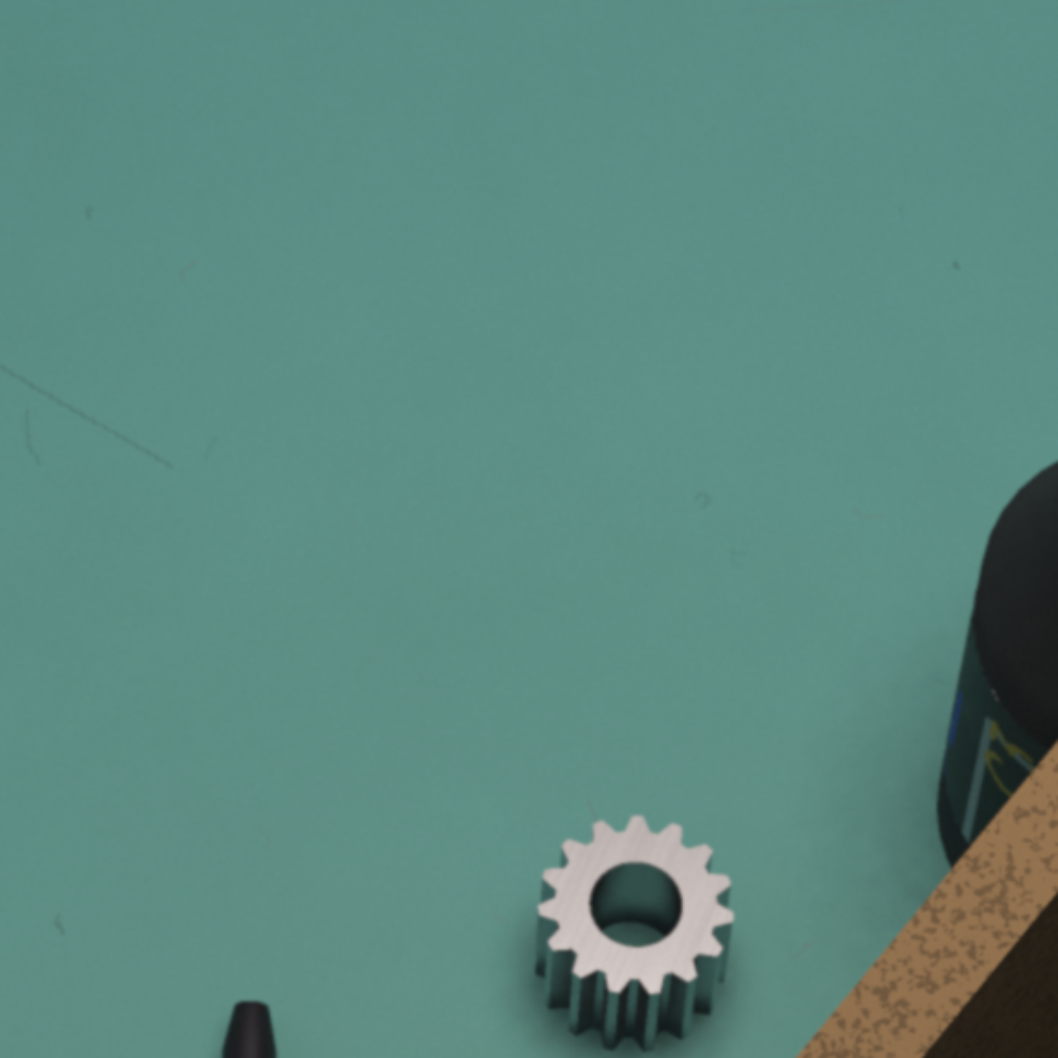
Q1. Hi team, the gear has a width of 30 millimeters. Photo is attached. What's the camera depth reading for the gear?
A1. The depth is 980 millimeters.

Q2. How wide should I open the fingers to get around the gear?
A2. 30 millimeters, as you mentioned.

